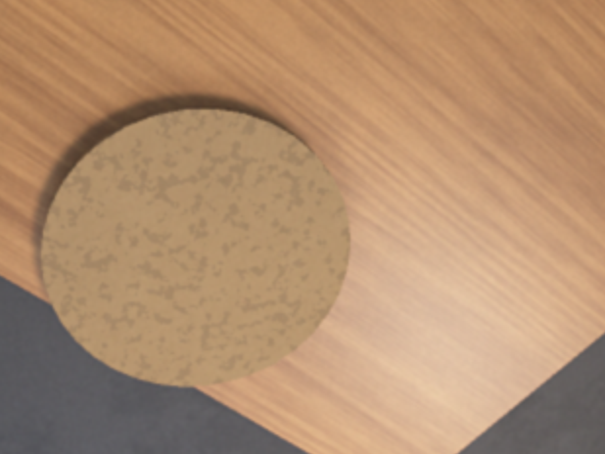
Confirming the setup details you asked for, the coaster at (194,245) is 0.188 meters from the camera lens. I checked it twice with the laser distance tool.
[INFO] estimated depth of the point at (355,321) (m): 0.215
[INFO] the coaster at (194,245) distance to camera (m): 0.188
